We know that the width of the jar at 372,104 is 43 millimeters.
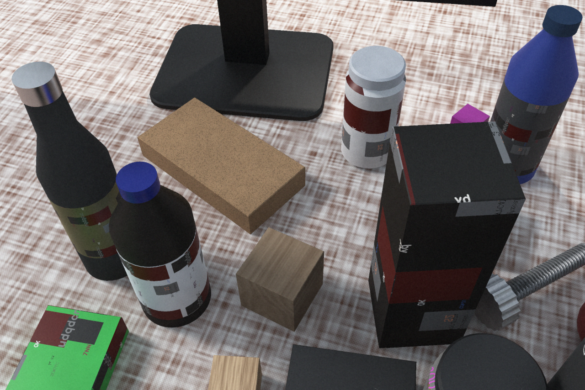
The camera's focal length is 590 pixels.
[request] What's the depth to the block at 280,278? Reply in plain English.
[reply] Depth: 377 millimeters.
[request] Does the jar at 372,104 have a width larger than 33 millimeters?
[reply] yes
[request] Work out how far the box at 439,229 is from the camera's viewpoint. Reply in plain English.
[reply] It's 290 millimeters away.
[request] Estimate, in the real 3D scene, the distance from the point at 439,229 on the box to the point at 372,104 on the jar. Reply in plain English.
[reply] It comes to 166 millimeters.
